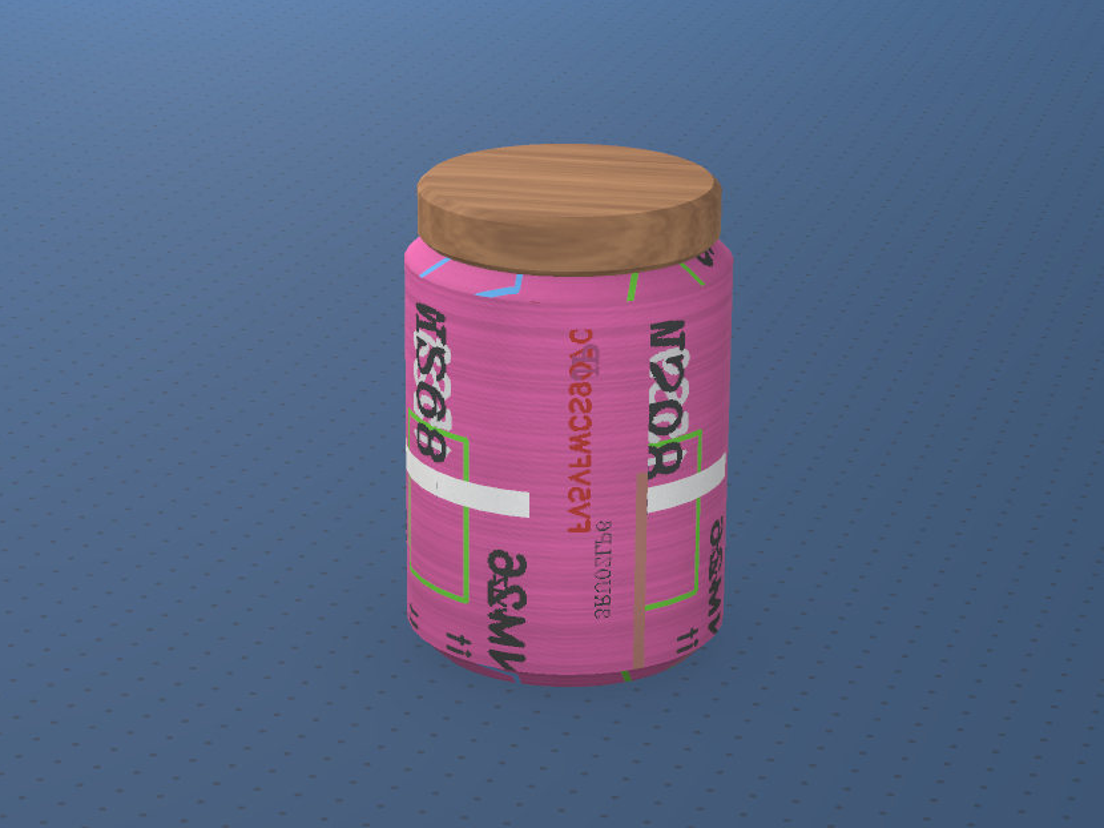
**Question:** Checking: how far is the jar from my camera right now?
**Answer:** Depth: 29.6 in.

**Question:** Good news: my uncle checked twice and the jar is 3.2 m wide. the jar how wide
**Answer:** About 3.2 in, going by the photo. Is 3.2 m a typo?

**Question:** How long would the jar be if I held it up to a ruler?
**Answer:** Maybe 5.5 in.

